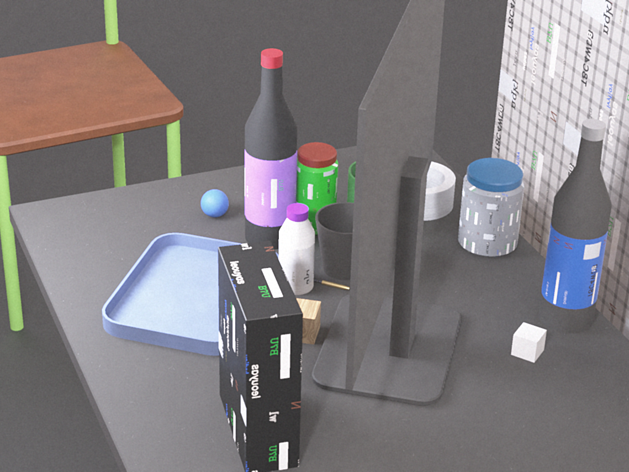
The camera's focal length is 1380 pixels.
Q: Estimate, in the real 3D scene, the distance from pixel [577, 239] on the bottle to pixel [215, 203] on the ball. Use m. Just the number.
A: 0.58
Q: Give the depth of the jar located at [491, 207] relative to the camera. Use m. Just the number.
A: 2.01
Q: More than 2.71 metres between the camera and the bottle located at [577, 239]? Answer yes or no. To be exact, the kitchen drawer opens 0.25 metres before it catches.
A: no
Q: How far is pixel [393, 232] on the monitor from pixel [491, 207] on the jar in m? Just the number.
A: 0.35
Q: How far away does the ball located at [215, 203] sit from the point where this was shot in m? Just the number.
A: 2.11
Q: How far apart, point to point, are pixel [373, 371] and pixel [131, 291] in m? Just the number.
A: 0.38
